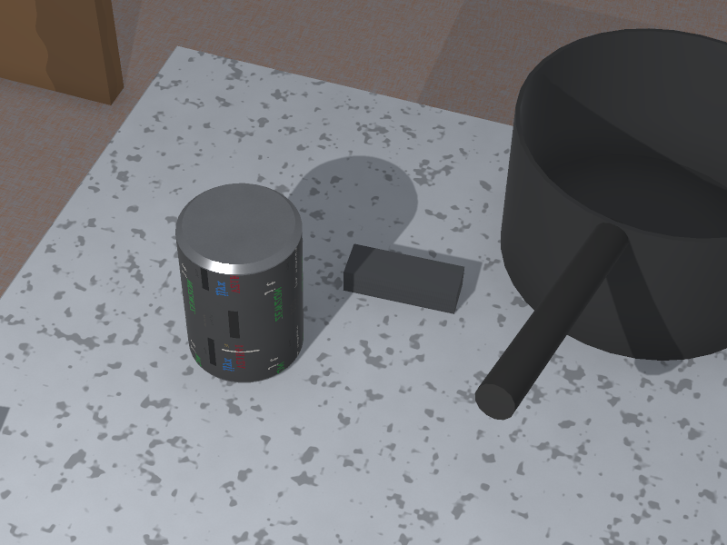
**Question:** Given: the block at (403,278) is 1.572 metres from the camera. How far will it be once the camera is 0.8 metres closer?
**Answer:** 0.772 metres

